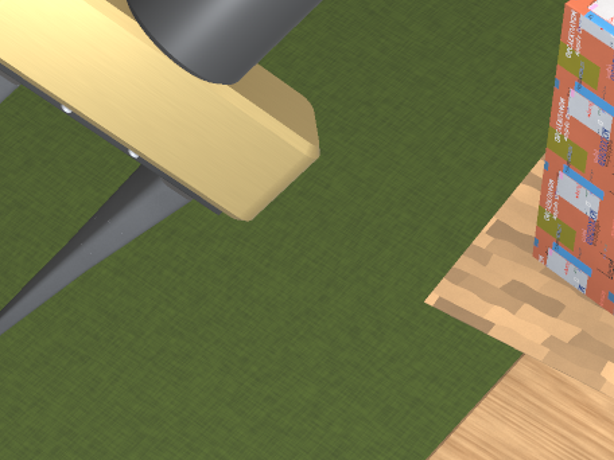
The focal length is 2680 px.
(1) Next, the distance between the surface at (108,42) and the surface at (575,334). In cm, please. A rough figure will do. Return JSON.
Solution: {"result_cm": 51}
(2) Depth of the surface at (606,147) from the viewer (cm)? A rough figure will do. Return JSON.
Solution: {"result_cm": 138}
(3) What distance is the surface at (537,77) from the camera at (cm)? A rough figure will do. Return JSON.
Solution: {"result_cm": 250}
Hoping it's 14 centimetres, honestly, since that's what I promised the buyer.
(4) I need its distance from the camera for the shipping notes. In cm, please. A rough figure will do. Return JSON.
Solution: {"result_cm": 250}
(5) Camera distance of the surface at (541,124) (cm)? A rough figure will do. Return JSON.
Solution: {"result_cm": 246}
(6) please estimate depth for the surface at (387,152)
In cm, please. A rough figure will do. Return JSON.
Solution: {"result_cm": 244}
